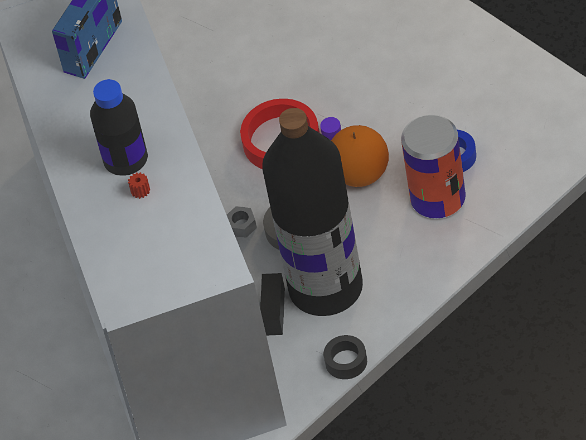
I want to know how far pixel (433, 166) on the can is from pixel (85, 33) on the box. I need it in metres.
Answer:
around 0.44 meters
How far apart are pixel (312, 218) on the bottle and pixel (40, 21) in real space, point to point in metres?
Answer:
around 0.4 meters
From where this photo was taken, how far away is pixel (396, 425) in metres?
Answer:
around 4.3 meters
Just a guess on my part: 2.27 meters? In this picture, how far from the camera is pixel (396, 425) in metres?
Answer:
around 4.3 meters
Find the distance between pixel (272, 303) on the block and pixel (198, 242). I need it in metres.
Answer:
around 0.27 meters
